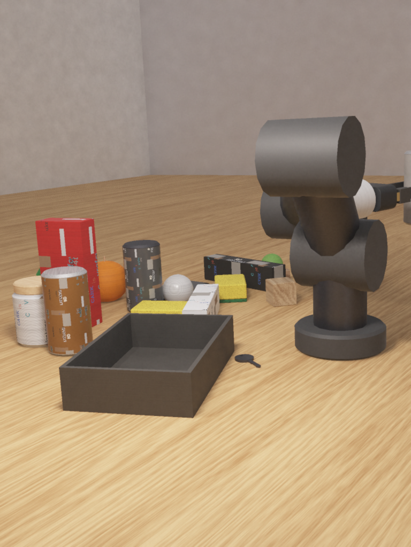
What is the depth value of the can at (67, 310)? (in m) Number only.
0.988
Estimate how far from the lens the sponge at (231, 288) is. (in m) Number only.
1.254
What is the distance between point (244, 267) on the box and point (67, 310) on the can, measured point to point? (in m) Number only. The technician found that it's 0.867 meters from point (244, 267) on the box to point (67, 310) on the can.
0.867
